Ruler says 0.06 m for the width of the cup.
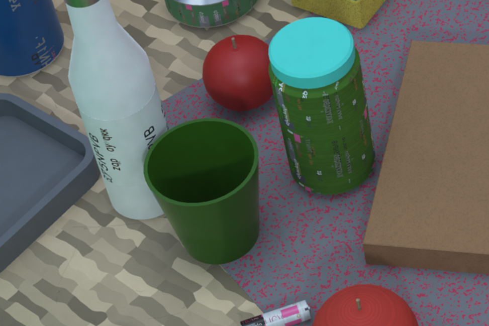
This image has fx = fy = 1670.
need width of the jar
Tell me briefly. 0.051 m
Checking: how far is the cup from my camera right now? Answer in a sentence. That's 0.985 m.
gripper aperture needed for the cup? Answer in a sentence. That's given as 0.06 m.
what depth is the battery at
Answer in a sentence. The depth is 0.926 m.
